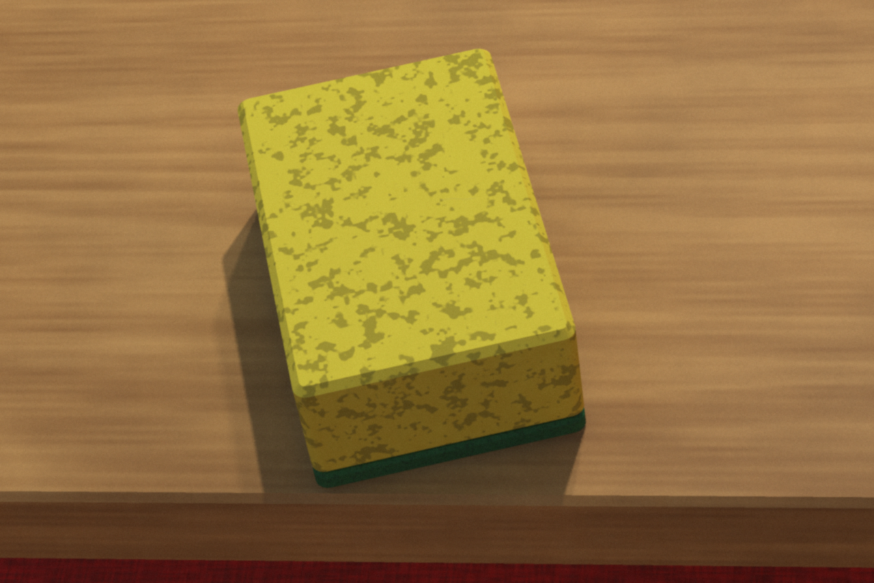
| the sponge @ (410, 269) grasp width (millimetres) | 72 |
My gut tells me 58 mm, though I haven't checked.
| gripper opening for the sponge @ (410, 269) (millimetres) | 72 |
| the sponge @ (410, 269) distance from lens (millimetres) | 612 |
